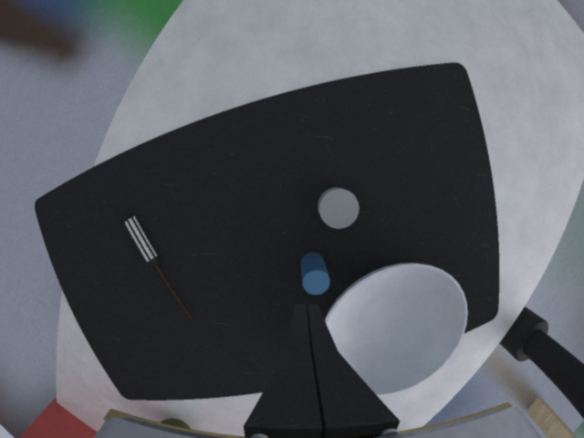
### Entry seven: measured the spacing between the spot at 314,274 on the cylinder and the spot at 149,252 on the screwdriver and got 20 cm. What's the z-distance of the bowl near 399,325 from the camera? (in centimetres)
34 cm from the camera.

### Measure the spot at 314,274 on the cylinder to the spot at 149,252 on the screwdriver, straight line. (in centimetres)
You said it's 20 cm.

